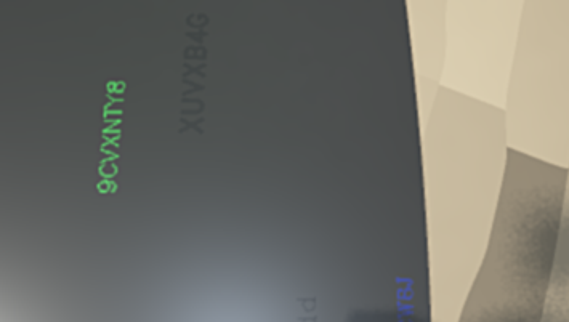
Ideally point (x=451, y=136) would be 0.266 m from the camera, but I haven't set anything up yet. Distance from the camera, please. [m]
About 0.199 m from the camera.
